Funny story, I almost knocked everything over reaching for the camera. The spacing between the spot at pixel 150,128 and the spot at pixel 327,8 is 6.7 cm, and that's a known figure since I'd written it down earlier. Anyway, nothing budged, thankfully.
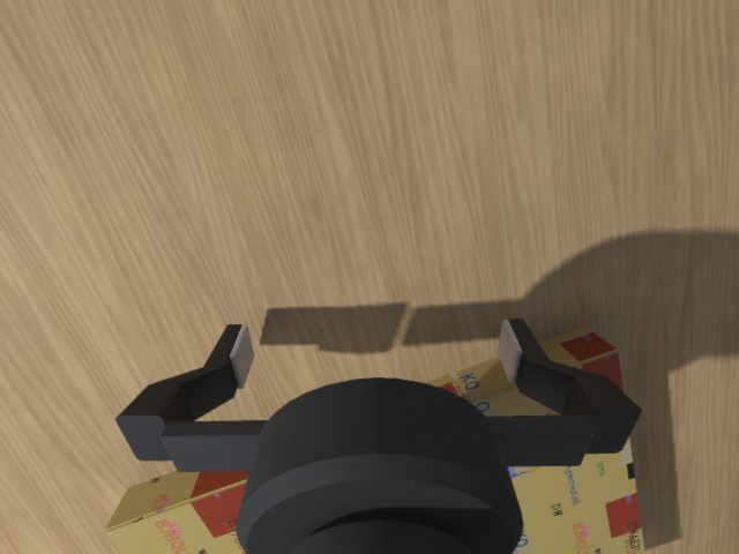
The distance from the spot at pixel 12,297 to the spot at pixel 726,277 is 27.8 cm.
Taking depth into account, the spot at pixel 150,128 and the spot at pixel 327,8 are 6.7 cm apart.
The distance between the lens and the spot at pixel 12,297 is 14.3 cm.
